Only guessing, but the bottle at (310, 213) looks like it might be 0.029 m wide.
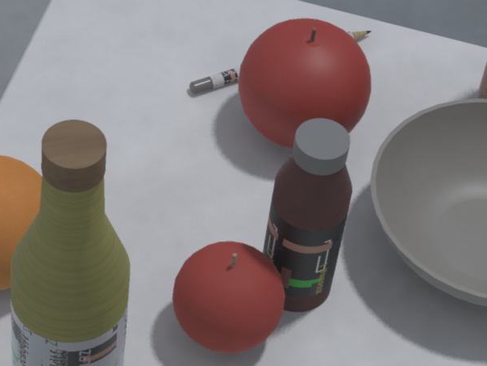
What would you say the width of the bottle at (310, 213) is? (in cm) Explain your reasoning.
Distance from the camera ≈ 97.1 cm
Endpoints: (270, 207), (345, 222)
Size in pixels = √((345 - 270)² + (222 - 207)²) = 76 px
Focal length ≈ 1730 px
Real size = distance from the camera × size in pixels / focal length = 97.1 × 76 / 1730 = 4.3 cm
